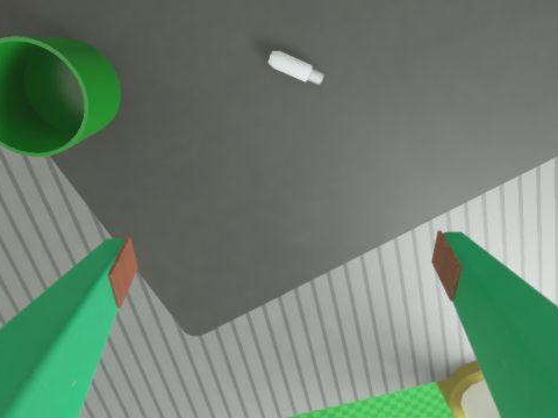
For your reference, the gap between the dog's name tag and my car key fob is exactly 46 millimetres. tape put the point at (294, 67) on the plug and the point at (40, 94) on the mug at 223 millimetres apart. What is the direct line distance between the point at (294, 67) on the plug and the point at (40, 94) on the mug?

223 millimetres

